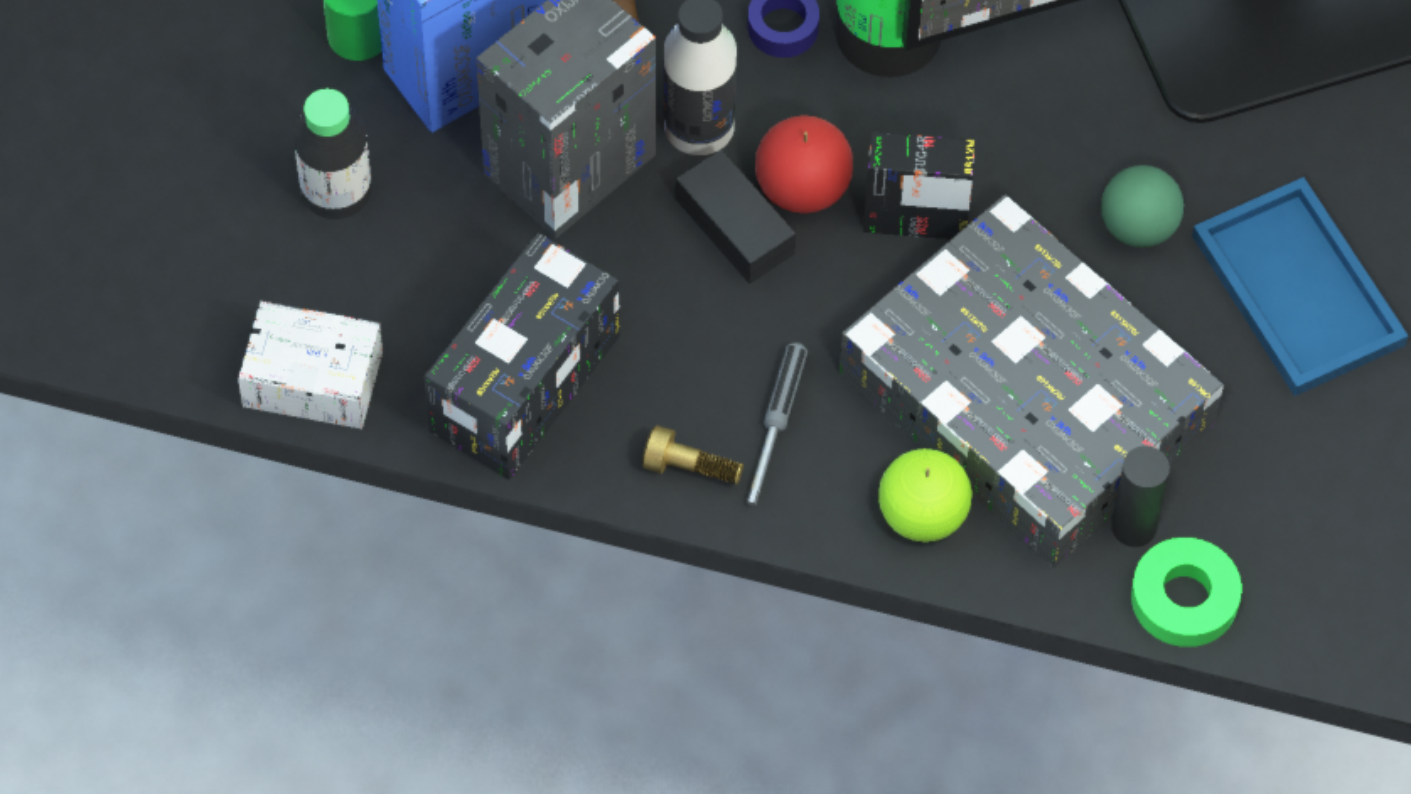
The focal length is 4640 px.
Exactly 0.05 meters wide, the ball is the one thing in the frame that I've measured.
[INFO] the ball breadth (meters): 0.05
